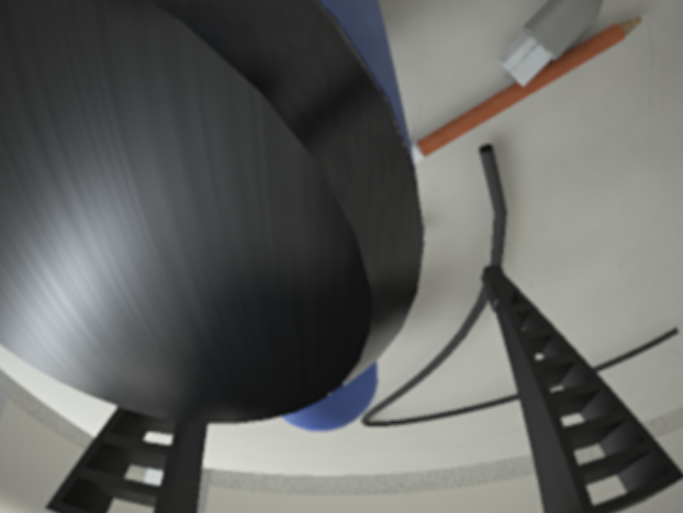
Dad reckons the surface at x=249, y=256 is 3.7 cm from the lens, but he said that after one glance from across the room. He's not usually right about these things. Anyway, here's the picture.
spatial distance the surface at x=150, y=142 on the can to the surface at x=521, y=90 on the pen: 14.1 cm.
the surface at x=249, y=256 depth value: 2.5 cm.
